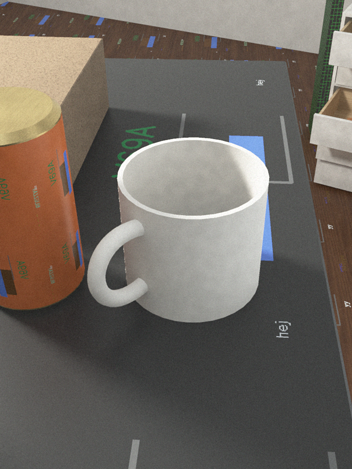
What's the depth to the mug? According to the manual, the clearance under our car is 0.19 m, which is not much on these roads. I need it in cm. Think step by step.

Physical size: about 8.5 cm
Endpoints: (120, 214), (261, 244)
Size in the image = sqrt((261 - 120)^2 + (244 - 214)^2) = 144 px
Focal length: about 570 px
Distance from the camera = focal length * physical size / size in the image = 570 * 8.5 / 144 = 33.6 cm
